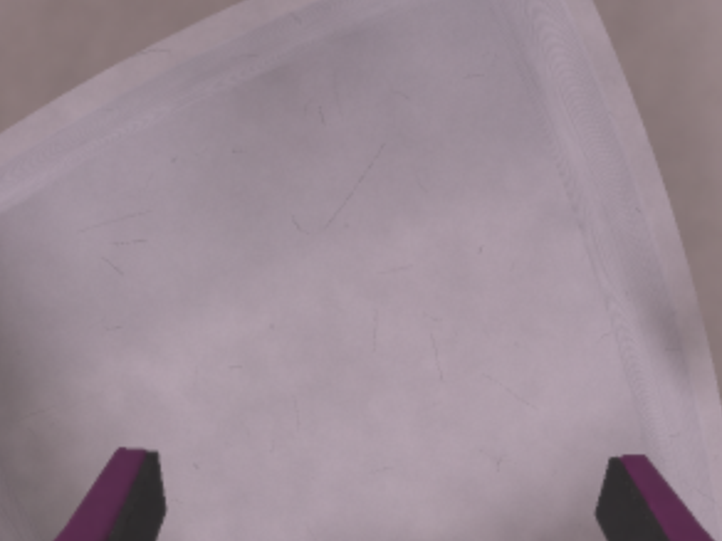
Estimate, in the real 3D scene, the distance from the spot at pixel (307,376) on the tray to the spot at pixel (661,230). About 90mm.
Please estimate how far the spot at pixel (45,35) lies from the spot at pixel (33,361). About 85mm.
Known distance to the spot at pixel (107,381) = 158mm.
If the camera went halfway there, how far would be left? 79mm.
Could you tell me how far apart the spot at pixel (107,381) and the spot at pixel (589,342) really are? About 125mm.
